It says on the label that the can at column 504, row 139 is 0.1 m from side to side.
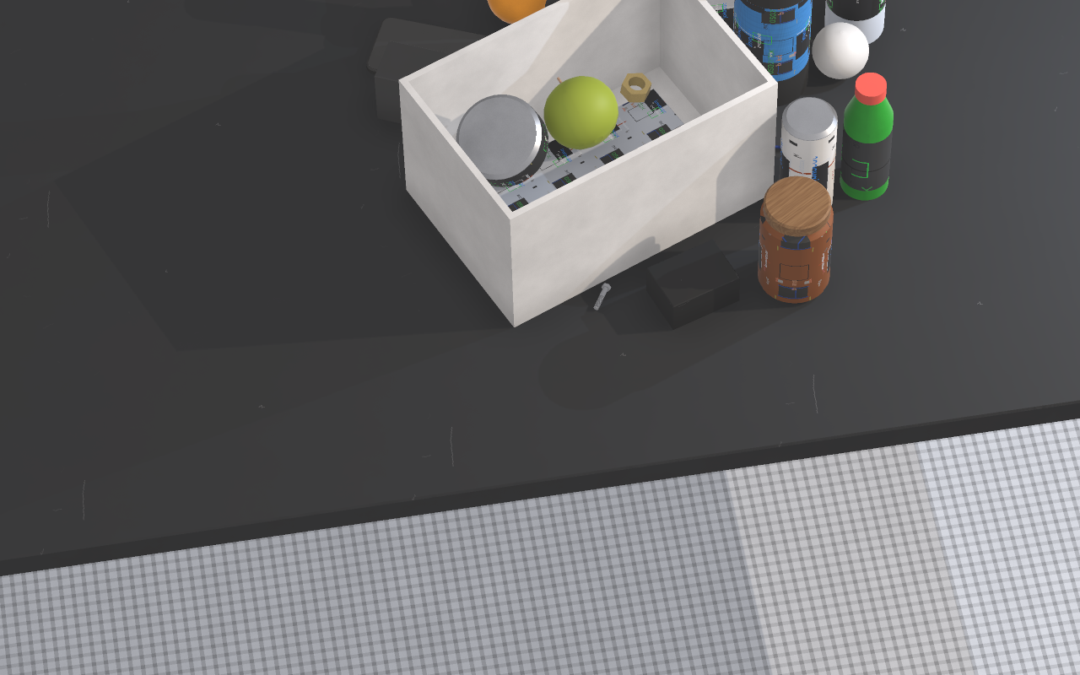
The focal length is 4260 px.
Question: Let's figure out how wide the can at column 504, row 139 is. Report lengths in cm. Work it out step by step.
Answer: Physical span ≈ 10.0 cm (from the question)
There's nothing to calculate: the width is 10.0 cm.
